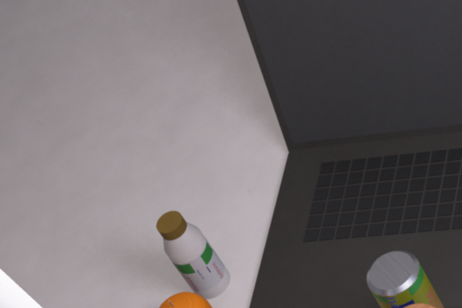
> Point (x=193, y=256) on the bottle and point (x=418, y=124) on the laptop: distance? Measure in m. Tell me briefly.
About 0.29m, straight-line.
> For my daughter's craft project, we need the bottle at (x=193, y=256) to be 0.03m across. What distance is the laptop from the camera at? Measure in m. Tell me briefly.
I'd estimate 1.88m.
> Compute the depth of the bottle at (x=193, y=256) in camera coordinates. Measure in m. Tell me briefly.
Looks like 1.81m.
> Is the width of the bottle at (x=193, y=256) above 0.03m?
yes
